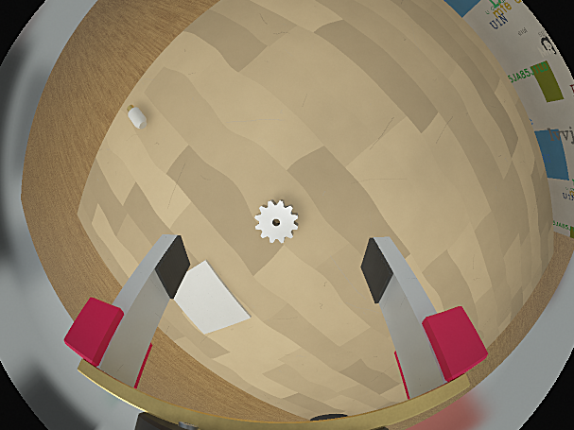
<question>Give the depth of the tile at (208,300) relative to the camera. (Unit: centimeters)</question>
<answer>21.1</answer>
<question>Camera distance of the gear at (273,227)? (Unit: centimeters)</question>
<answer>17.8</answer>
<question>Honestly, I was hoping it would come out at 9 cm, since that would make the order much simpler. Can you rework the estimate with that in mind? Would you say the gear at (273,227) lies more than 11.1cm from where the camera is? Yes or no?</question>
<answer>Yes</answer>
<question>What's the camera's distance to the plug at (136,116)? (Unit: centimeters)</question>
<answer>16.3</answer>
